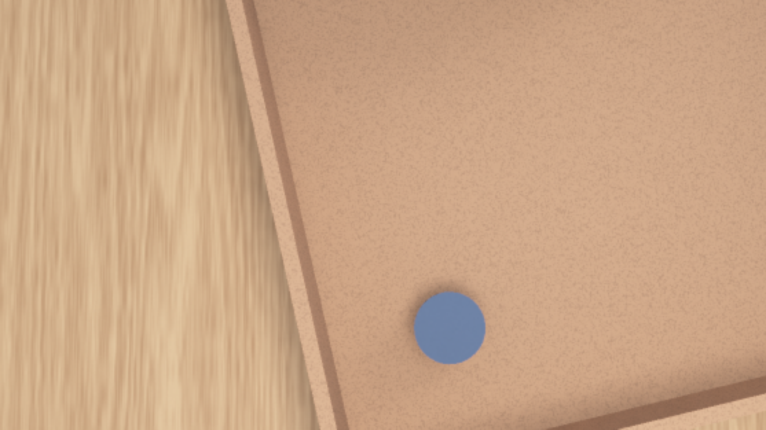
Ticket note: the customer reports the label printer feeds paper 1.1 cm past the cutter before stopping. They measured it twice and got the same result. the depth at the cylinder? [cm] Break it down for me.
Actual size: about 3.7 cm
Edge pixels: (414, 327), (484, 327)
Size in pixels = 484 - 414 = 70 px
Focal length: about 1360 px
Distance = focal length * actual size / size in pixels = 1360 * 3.7 / 70 = 71.9 cm
